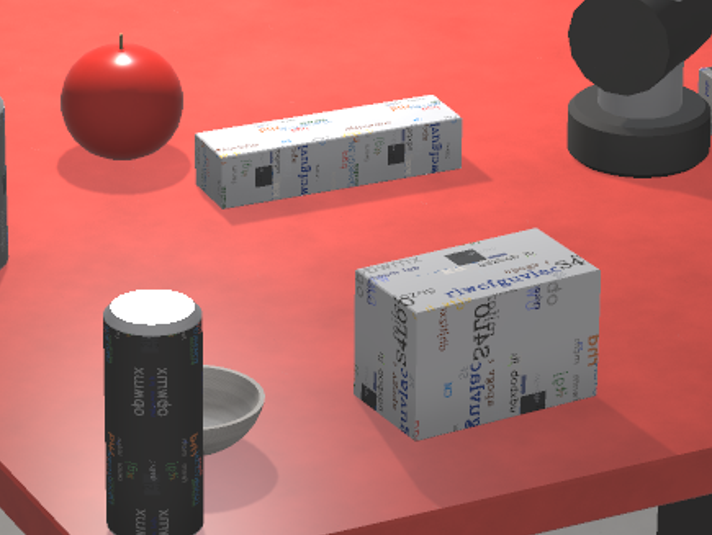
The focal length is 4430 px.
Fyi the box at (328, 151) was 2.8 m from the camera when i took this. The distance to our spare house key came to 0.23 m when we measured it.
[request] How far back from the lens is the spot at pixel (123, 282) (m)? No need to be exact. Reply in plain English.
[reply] The distance between the lens and the spot at pixel (123, 282) is 2.7 m.
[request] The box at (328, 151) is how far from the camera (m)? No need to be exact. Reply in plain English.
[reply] The box at (328, 151) has a depth from the camera of 2.8 m.
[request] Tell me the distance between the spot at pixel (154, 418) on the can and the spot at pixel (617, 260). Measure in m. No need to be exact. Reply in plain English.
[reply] From the spot at pixel (154, 418) on the can to the spot at pixel (617, 260) it is 0.5 m.
